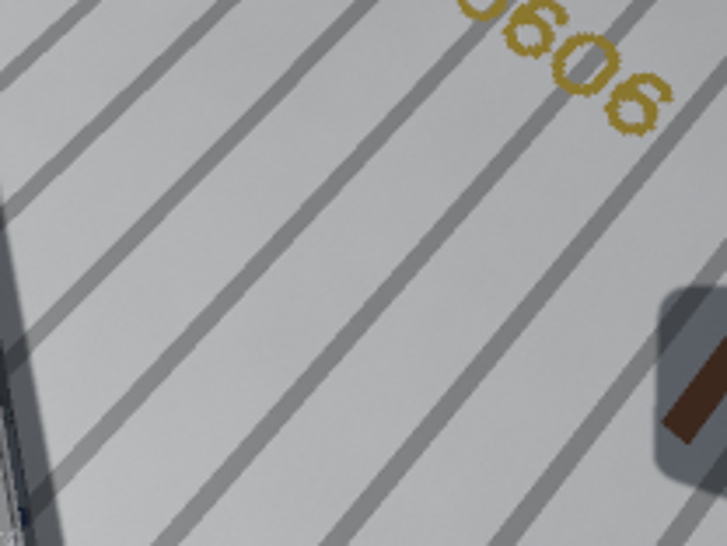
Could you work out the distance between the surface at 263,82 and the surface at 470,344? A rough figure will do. ~6 centimetres
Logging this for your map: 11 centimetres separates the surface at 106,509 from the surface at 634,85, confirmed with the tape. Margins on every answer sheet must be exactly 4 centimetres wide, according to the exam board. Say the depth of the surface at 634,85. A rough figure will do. ~16 centimetres
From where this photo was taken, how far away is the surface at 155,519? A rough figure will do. ~13 centimetres
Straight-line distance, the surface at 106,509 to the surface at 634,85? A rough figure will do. 11 centimetres
